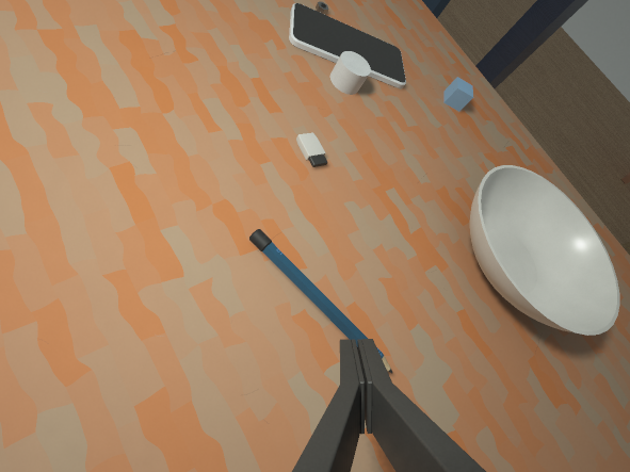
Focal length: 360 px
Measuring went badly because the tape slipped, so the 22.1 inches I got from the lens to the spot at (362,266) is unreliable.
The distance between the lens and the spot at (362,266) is 11 inches.
